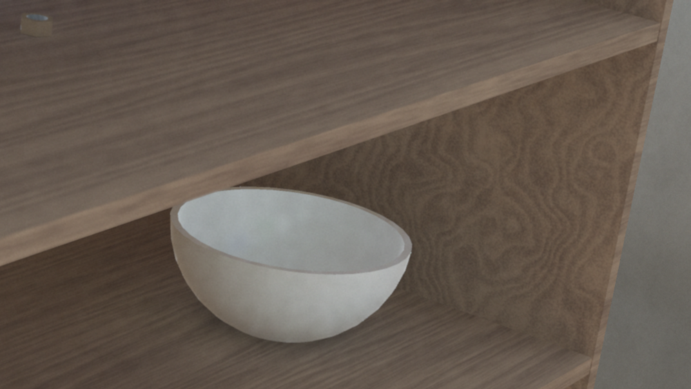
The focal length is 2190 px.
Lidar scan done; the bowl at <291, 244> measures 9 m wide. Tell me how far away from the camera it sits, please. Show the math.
9 m can't be right, so I'll go by the picture.
Physical size: about 8.6 cm
Opposite edges: (174, 248), (397, 283)
Size in the image = sqrt((397 - 174)^2 + (283 - 248)^2) = 226 px
Depth = focal length * physical size / size in the image = 2190 * 8.6 / 226 = 83.3 cm
